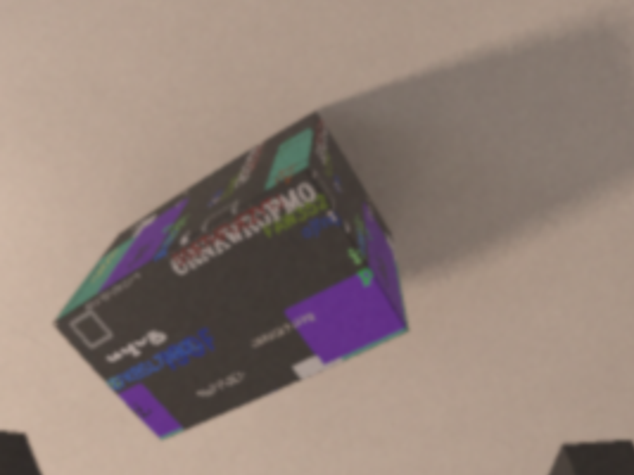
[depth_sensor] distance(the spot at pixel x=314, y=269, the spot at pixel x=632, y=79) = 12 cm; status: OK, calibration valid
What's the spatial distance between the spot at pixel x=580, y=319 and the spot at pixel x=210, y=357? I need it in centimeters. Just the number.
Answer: 13.7
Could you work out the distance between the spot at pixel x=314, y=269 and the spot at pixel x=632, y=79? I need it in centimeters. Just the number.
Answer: 12
